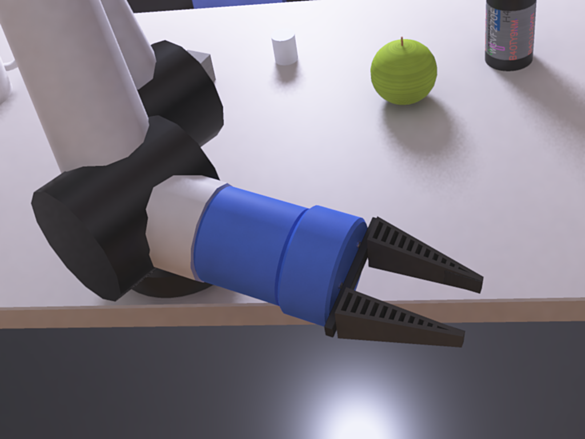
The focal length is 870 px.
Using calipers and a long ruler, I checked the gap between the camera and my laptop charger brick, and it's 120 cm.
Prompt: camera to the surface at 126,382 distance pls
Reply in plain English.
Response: The scene depth at the surface at 126,382 is 161.4 cm.

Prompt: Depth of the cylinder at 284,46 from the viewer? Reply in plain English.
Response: The cylinder at 284,46 has a depth from the camera of 104.4 cm.

